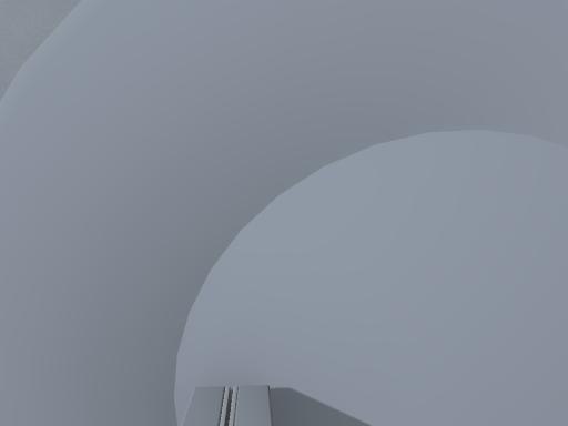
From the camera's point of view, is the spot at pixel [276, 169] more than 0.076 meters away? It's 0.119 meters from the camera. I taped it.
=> yes
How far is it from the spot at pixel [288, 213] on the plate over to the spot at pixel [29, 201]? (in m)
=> 0.069 meters
